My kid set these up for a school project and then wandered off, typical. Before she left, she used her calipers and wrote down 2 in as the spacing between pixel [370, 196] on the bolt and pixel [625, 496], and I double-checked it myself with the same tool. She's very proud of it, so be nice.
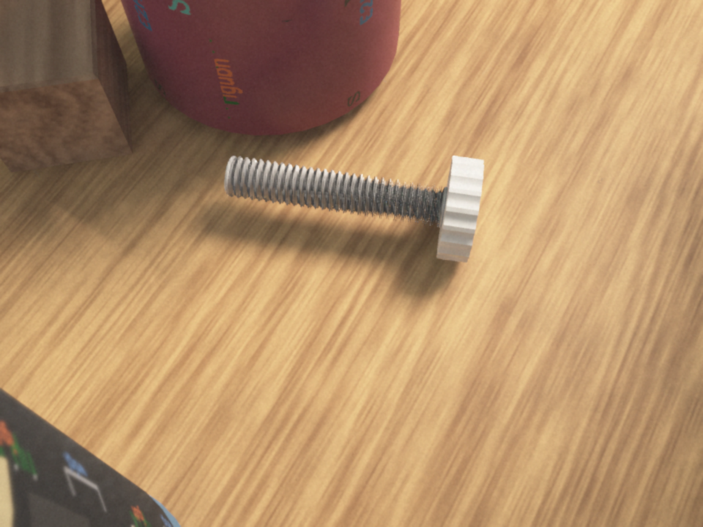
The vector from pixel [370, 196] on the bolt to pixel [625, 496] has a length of 2 in.
